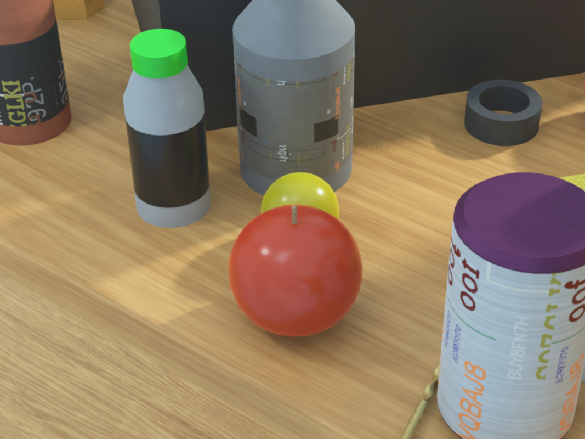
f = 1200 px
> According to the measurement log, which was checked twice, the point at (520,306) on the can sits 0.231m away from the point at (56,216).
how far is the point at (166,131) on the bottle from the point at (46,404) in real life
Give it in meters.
roughly 0.757m
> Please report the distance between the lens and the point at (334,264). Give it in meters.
roughly 0.433m
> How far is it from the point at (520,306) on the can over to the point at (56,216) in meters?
0.231m
